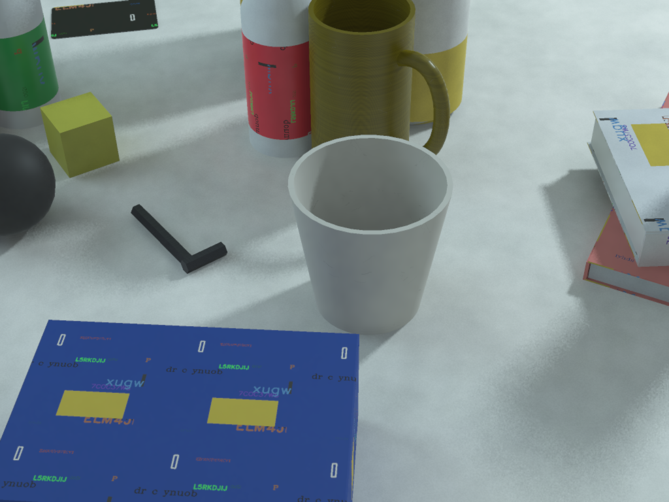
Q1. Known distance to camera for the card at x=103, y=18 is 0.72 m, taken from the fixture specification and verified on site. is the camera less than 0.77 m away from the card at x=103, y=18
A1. Yep

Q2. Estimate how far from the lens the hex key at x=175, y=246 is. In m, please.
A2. 0.52

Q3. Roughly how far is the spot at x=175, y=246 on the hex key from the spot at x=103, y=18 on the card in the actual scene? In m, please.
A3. 0.27

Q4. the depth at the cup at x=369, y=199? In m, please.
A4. 0.5

